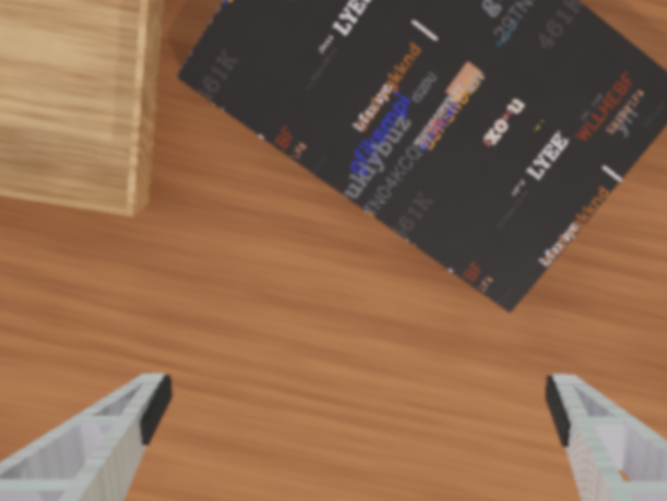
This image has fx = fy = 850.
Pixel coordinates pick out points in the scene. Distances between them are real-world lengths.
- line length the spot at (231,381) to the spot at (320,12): 21.9 centimetres
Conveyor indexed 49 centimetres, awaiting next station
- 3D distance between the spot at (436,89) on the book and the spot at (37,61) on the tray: 20.9 centimetres
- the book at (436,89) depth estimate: 43.1 centimetres
